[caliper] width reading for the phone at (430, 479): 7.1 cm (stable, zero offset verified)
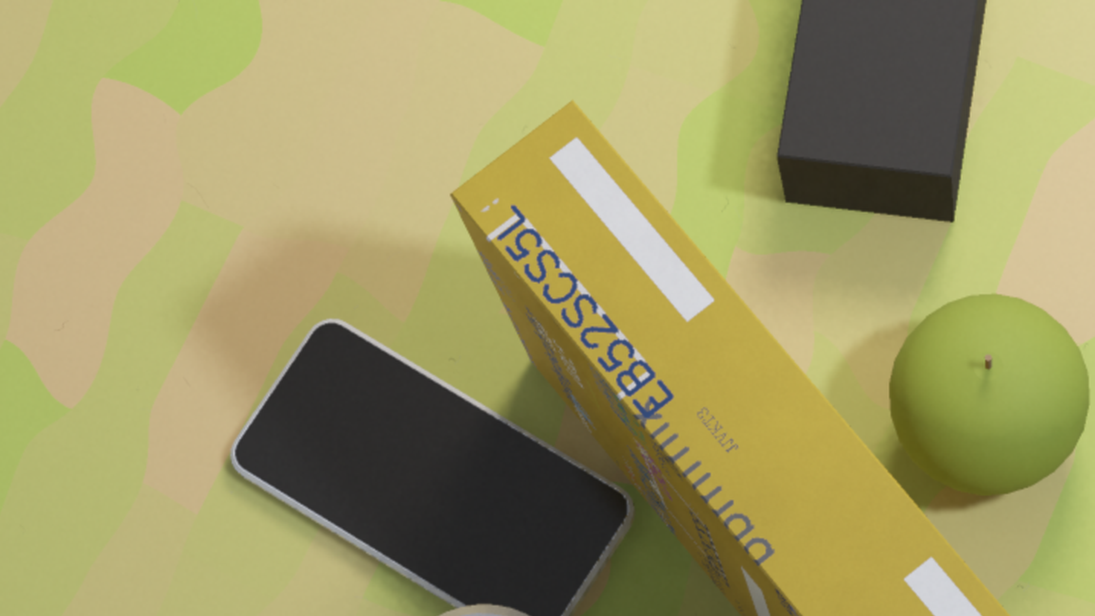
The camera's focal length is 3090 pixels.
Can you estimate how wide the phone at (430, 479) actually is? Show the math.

True size = 7.1 cm (your figure)
There's nothing to calculate: the width is 7.1 cm.
